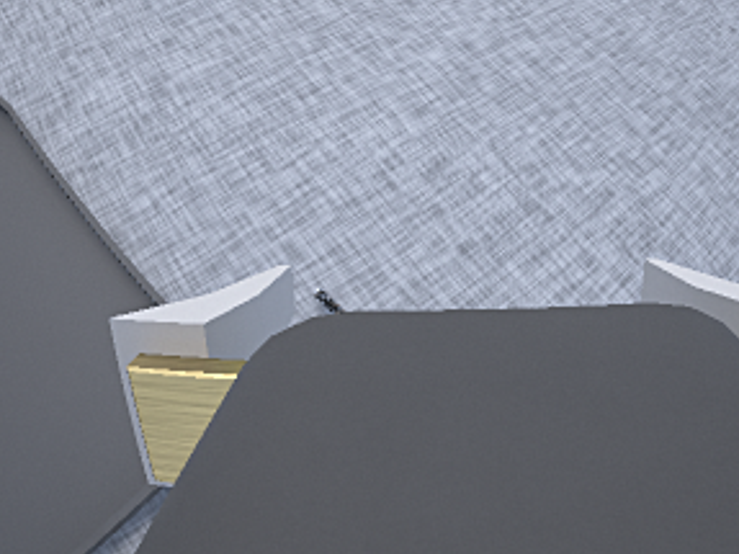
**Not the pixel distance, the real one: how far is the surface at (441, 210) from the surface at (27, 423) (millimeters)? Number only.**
211

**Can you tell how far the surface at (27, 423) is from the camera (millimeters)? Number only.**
220

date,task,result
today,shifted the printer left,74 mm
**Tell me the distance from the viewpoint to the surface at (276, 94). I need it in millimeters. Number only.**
305

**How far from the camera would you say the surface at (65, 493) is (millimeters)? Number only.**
212

